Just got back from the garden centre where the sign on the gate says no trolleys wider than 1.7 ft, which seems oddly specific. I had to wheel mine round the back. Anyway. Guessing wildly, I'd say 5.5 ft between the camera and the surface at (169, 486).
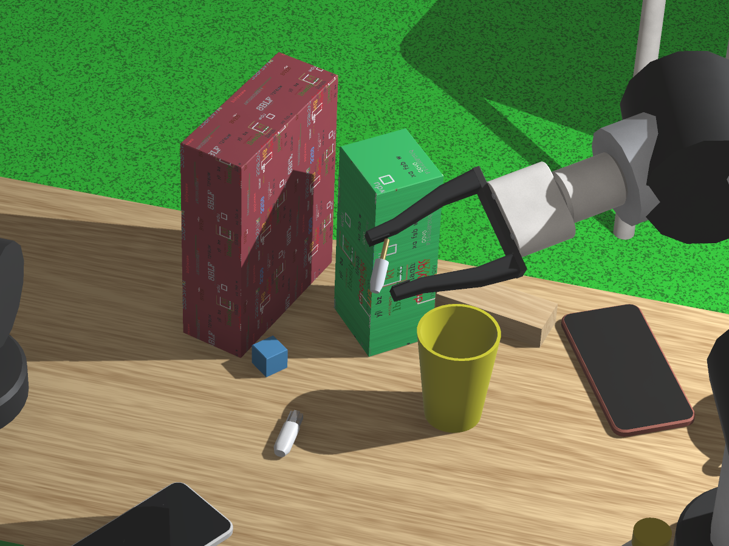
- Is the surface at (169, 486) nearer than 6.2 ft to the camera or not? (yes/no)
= No.
